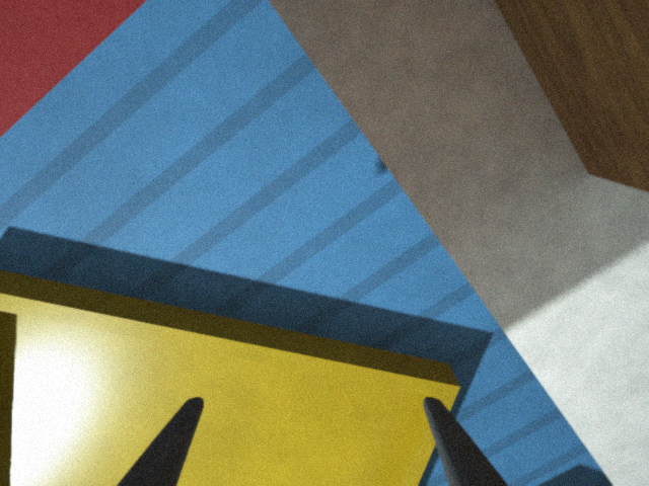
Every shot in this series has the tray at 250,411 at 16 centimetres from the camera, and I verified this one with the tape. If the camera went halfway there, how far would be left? 8 centimetres
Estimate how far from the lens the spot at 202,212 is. ~13.7 centimetres
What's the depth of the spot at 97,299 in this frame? ~13.9 centimetres
